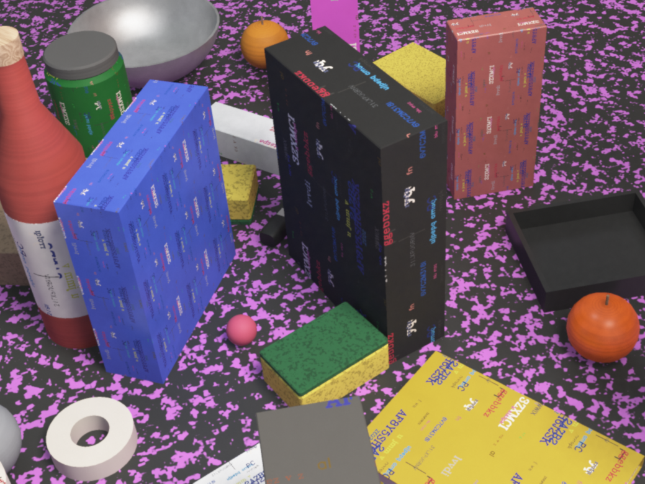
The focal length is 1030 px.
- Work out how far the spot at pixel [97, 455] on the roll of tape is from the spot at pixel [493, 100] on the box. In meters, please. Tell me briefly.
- I get 0.487 m.
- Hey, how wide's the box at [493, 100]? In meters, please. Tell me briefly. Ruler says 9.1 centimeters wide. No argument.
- 0.091 m
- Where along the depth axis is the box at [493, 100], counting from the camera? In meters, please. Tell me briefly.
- The camera is 0.985 m from the box at [493, 100].
